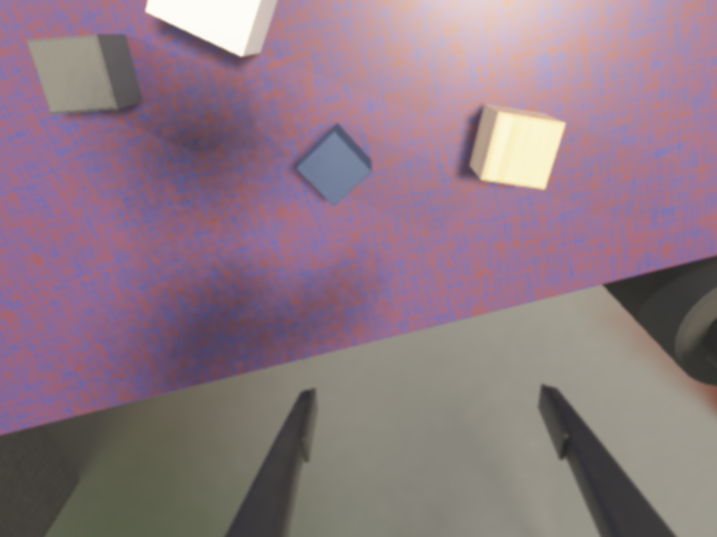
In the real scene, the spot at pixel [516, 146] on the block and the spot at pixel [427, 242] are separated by 0.09 m, point to point.
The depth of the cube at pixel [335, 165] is 0.27 m.
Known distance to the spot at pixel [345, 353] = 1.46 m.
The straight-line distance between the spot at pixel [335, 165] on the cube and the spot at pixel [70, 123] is 0.16 m.
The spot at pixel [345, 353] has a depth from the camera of 1.46 m.
